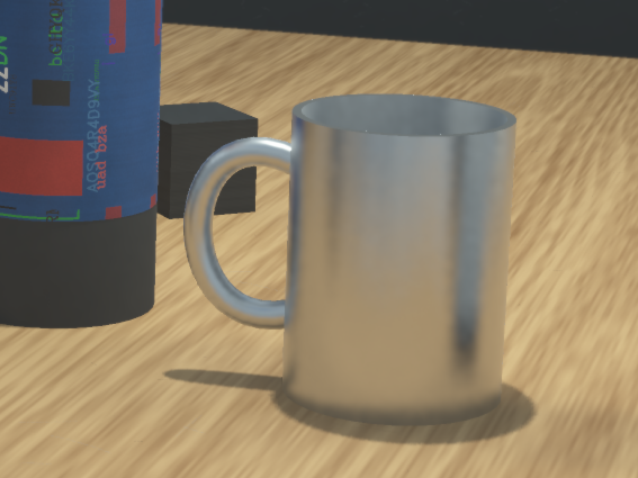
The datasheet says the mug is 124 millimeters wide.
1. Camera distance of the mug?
838 millimeters.
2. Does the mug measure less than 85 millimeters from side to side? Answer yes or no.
No.
